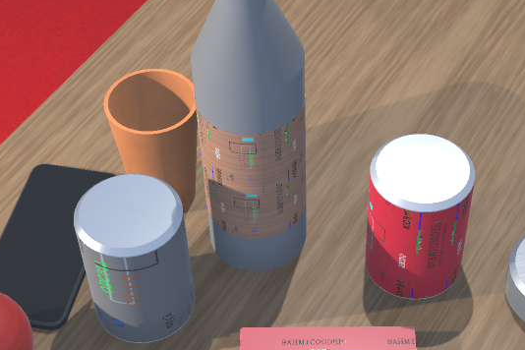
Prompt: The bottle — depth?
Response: That's 29.5 in.

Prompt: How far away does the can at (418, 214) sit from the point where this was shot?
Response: Somewhere near 31.2 in.

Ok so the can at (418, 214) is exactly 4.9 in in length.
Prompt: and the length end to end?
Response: It's 4.9 in long.

